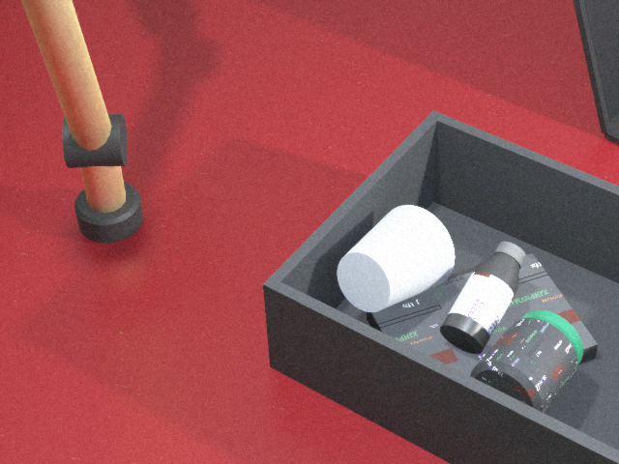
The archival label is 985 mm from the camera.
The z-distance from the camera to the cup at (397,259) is 1284 mm.
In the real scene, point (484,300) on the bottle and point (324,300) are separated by 166 mm, point to point.
